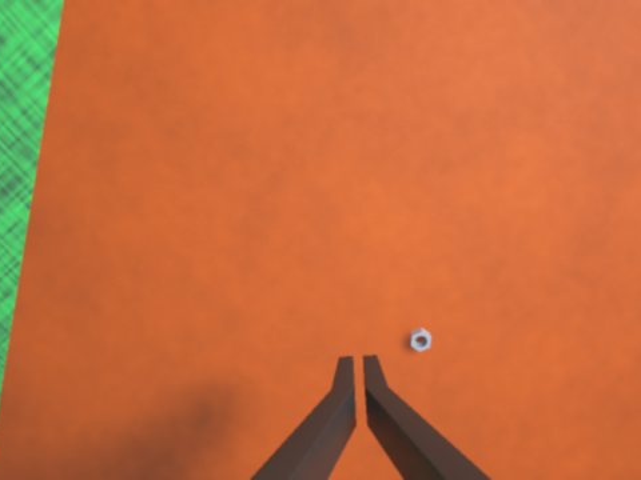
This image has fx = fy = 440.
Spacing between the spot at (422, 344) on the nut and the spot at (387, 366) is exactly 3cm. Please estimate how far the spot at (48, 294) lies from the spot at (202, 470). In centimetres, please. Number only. 17.1
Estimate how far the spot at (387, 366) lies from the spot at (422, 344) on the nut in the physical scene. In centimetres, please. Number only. 3
